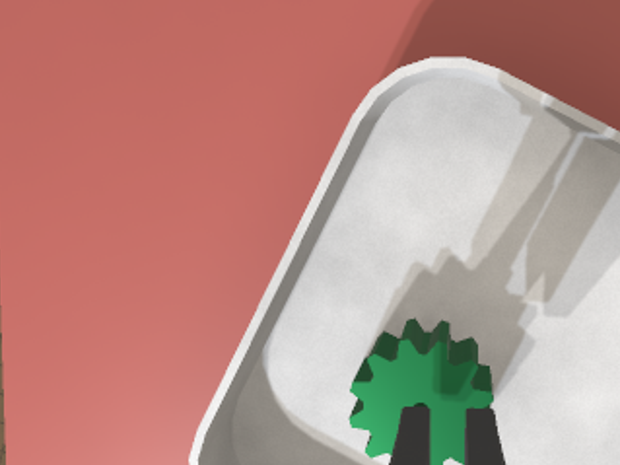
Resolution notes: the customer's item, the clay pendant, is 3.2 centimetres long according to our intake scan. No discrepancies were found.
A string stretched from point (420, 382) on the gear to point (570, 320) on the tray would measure 6 centimetres.
